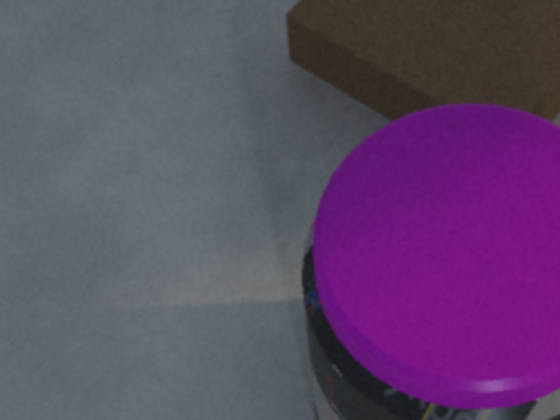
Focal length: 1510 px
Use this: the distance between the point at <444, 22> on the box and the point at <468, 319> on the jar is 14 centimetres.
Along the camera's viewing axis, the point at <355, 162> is 30.1 centimetres out.
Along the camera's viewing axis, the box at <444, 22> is 40.4 centimetres out.
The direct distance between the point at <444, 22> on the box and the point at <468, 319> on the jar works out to 14 centimetres.
